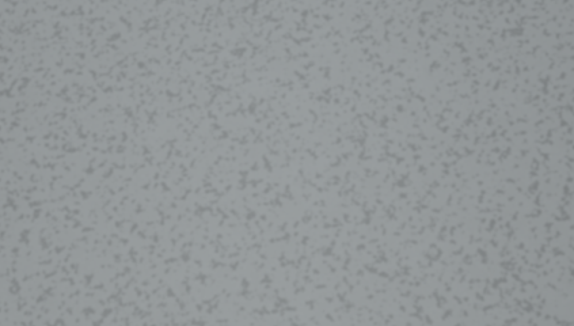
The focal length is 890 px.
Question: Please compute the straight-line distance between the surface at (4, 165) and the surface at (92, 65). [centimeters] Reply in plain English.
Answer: Around 3.3 cm.

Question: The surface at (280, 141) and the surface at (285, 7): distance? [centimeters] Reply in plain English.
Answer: Somewhere around 4.1 cm.

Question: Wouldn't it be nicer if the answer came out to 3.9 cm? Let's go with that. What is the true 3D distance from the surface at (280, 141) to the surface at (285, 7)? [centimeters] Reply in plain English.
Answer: About 4.1 cm, straight-line.

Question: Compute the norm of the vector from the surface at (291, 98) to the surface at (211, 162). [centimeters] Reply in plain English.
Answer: roughly 2.5 cm

